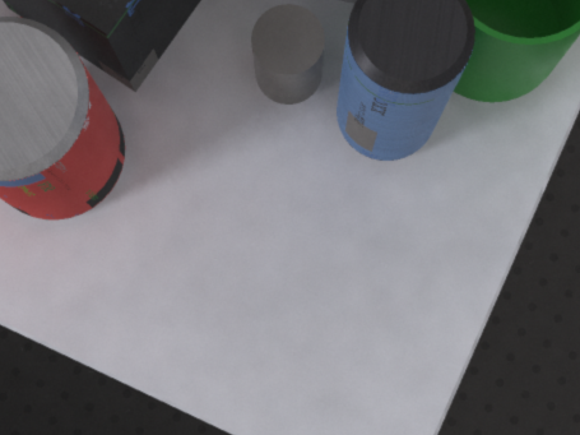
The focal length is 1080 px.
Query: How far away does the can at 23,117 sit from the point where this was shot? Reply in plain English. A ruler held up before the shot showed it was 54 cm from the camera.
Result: Relative to the camera, the can at 23,117 sits at a depth of 54 cm.
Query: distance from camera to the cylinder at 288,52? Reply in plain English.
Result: The distance between the lens and the cylinder at 288,52 is 61.3 cm.
